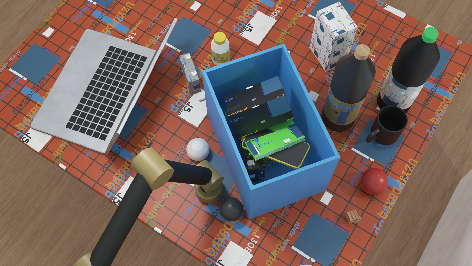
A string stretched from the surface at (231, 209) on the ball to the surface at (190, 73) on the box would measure 0.37 m.
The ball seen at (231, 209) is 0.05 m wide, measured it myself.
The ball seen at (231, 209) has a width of 0.05 m.
